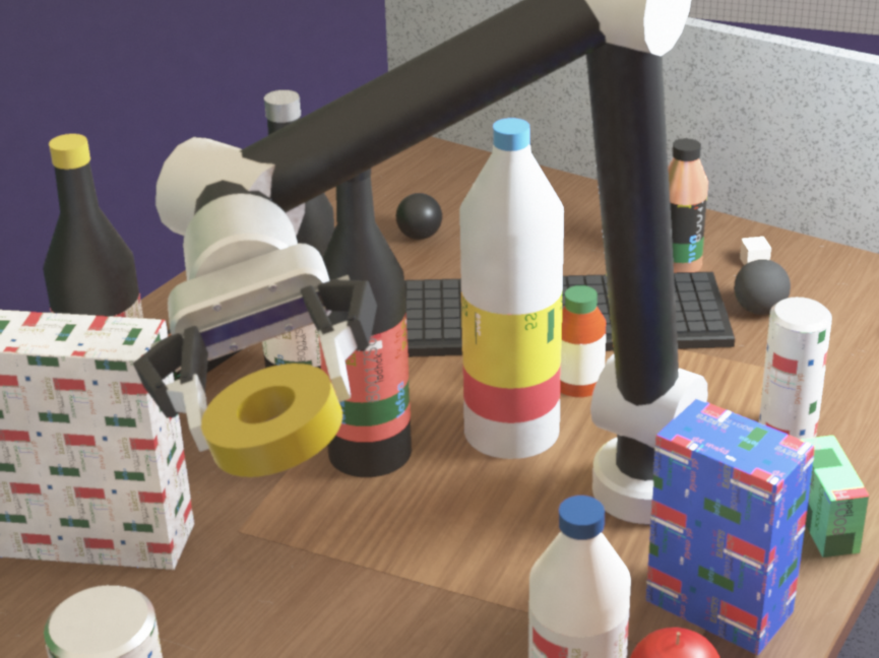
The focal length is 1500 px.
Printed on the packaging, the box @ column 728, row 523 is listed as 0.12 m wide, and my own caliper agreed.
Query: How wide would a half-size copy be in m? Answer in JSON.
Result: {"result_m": 0.06}
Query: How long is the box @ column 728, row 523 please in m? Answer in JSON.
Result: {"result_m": 0.185}
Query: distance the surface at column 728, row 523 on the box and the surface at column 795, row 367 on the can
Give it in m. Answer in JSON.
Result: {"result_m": 0.263}
